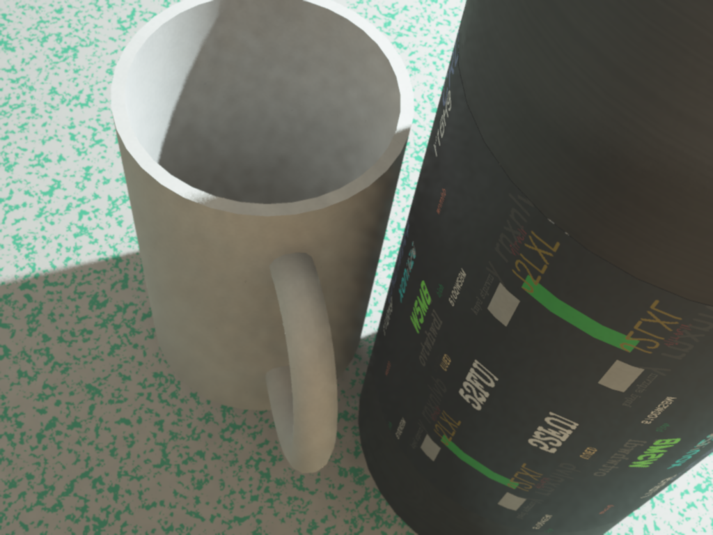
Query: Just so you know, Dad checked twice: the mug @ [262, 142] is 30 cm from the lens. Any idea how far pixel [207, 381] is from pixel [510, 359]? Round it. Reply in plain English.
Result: Straight line: 14 cm.
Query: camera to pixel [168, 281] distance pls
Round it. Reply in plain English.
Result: 25 cm from the camera.
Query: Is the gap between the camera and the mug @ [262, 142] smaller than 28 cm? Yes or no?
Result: no
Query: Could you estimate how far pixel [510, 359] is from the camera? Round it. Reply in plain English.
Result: 18 cm.
